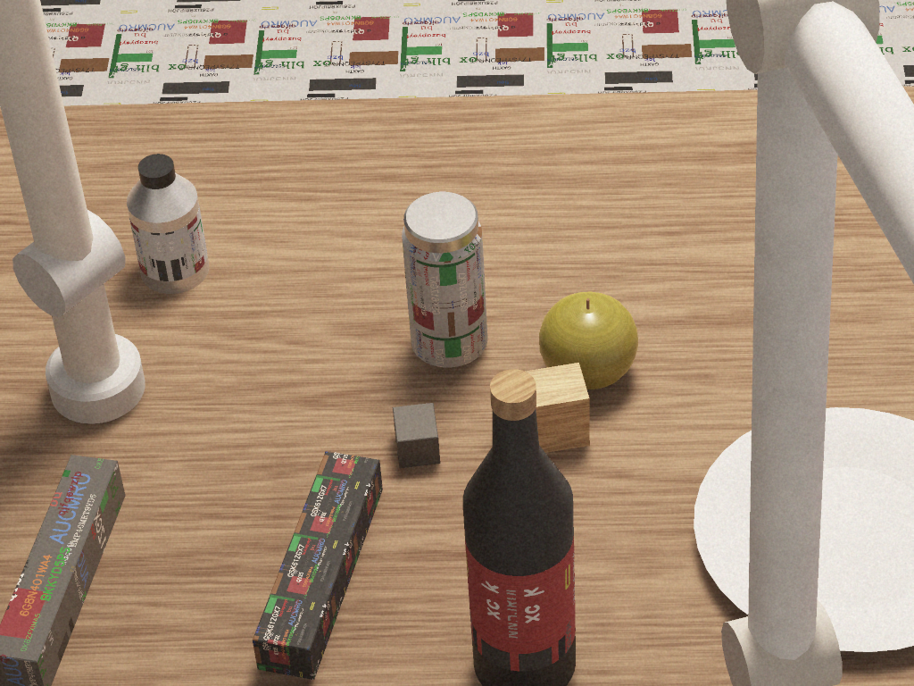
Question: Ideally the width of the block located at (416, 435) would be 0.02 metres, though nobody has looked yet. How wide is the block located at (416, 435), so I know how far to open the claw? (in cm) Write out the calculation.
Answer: Depth: about 187.0 cm
Edge pixels: (395, 438), (437, 432)
Span in the image = sqrt((437 - 395)^2 + (438 - 432)^2) = 42 px
Focal length: about 2360 px
Physical span = depth * span in the image / focal length = 187.0 * 42 / 2360 = 3.3 cm
